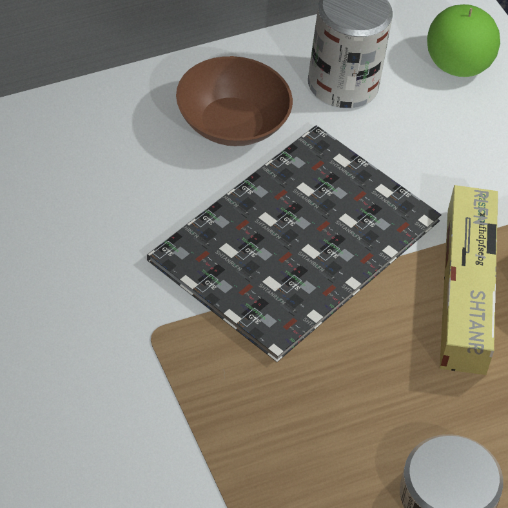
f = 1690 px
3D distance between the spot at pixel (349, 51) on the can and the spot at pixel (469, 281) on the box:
0.27 meters.
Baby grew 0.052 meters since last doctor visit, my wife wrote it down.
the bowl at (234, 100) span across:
0.11 meters.
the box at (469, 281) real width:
0.05 meters.
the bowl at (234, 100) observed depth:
1.71 meters.
